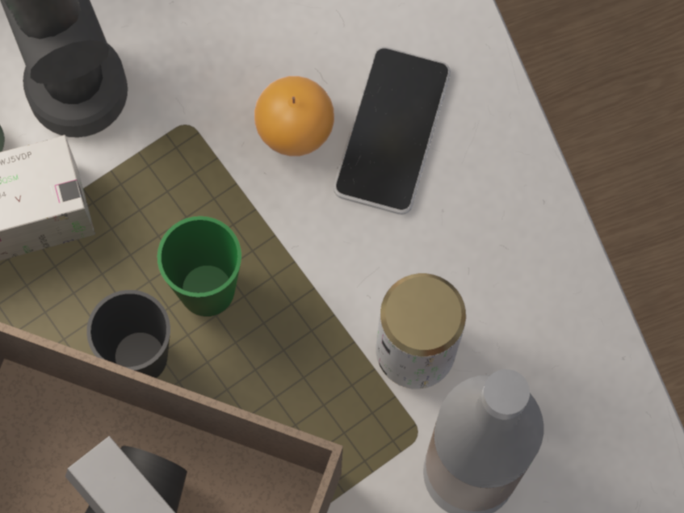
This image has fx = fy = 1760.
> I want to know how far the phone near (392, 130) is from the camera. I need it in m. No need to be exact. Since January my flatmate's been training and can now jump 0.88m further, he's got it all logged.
Roughly 1.5m
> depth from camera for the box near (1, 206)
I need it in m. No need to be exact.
Roughly 1.4m
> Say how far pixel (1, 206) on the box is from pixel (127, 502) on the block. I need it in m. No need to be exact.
Roughly 0.3m
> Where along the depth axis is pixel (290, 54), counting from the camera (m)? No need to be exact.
Roughly 1.5m
